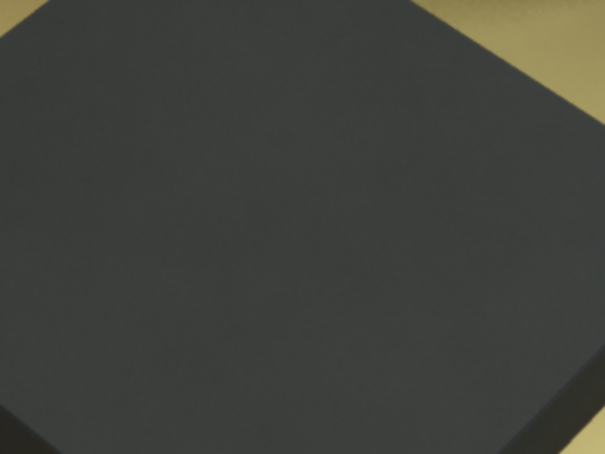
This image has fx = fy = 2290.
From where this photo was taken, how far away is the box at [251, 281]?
roughly 0.488 meters
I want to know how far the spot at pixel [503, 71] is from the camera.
roughly 0.529 meters
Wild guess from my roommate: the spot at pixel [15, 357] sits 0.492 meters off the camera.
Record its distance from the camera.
roughly 0.472 meters
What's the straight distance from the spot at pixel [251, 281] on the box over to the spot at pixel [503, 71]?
roughly 0.085 meters
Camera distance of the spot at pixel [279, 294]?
roughly 0.486 meters
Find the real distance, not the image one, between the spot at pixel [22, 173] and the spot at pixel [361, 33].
roughly 0.088 meters
